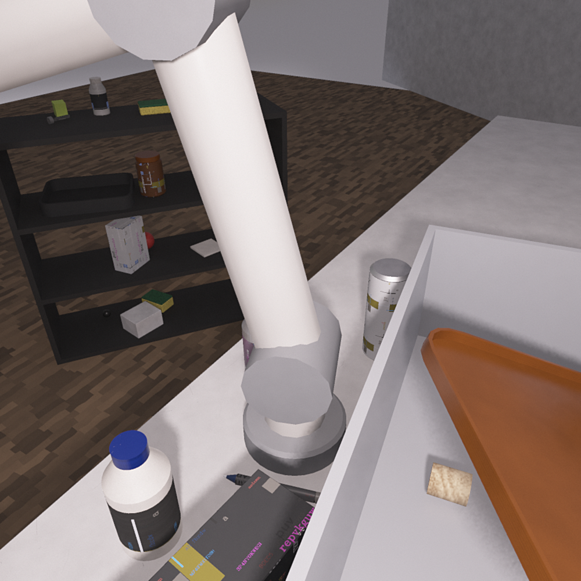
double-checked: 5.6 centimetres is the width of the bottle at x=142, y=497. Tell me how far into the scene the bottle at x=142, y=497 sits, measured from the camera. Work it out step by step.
True size ≈ 5.6 cm, as given
Edge pixels: (107, 502), (175, 487)
Size in pixels = √((175 − 107)² + (502 − 487)²) = 70 px
Focal length ≈ 510 px
Depth = focal length × true size ÷ size in pixels = 510 × 5.6 ÷ 70 = 40.8 cm
